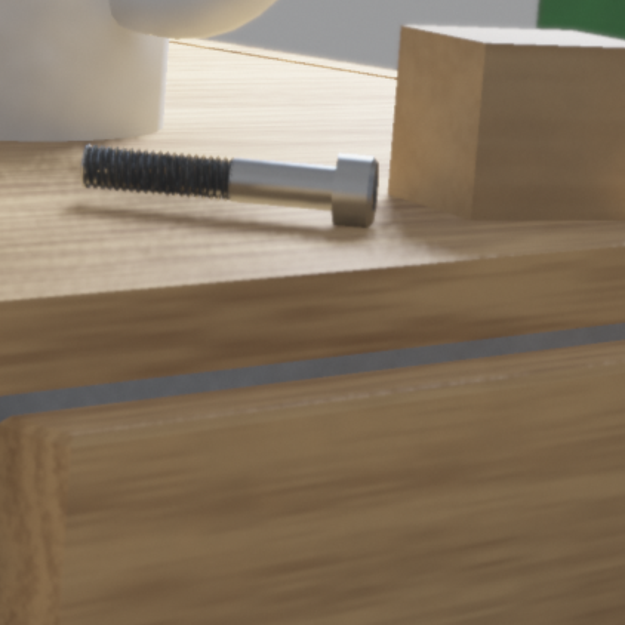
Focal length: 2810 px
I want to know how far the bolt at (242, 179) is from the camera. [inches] Maybe 14.3 in.
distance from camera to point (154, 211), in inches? Estimated at 14.4 in.
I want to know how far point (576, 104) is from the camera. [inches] Roughly 15.1 in.
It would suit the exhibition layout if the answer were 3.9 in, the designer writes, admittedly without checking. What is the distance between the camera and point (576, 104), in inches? Point (576, 104) sits about 15.1 in away.
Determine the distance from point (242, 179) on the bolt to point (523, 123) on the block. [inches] Straight line: 1.7 in.
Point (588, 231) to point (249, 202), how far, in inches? I get 1.8 in.
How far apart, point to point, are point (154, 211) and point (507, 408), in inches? I get 2.3 in.
